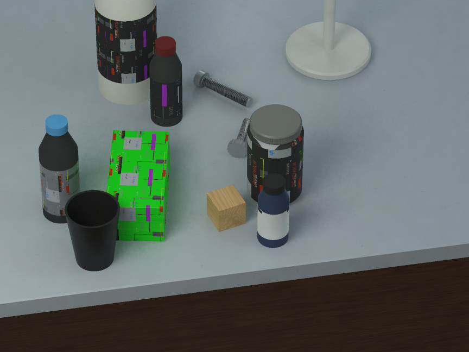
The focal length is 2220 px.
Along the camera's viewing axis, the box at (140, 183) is 3 m out.
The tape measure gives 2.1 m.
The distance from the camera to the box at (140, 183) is 2.1 m.
